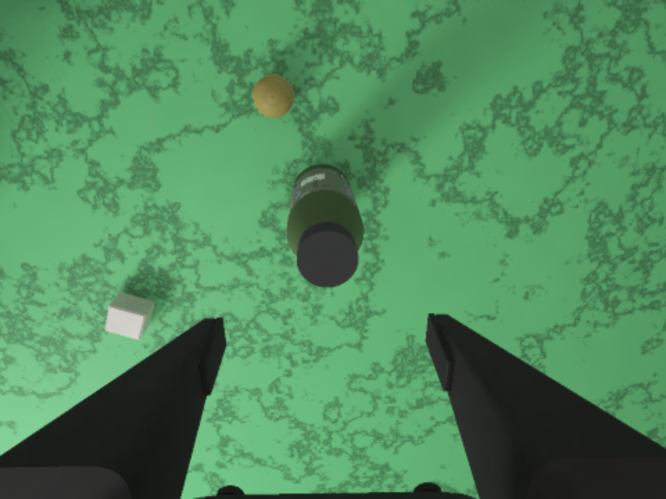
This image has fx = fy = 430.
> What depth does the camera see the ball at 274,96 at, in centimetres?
approximately 26.2 centimetres
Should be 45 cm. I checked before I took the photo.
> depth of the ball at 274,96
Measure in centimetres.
45 centimetres
